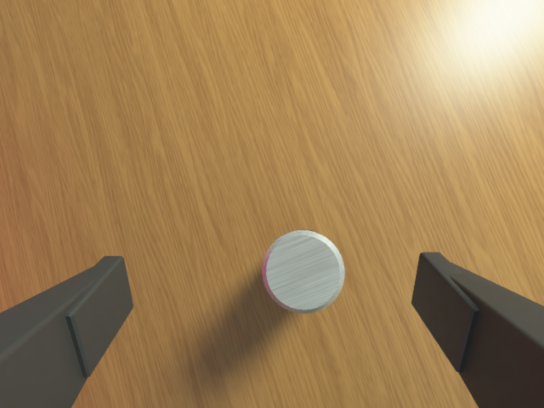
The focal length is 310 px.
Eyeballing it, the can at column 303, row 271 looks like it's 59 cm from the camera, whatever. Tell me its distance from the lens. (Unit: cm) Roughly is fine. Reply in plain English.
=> It's about 24 cm away.
